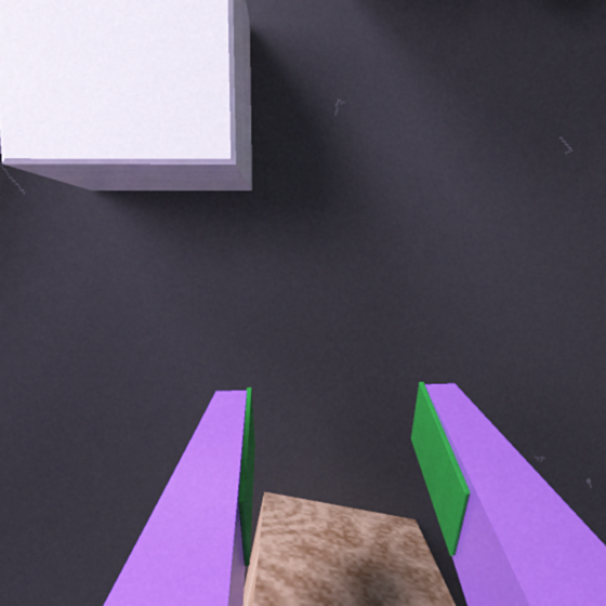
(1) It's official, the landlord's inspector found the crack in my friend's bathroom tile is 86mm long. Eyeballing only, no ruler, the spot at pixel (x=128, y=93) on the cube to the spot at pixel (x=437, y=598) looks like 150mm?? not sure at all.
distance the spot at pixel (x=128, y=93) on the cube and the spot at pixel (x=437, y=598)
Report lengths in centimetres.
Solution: 12.7 cm
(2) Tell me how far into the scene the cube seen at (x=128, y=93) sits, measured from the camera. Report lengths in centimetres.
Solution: 9.2 cm
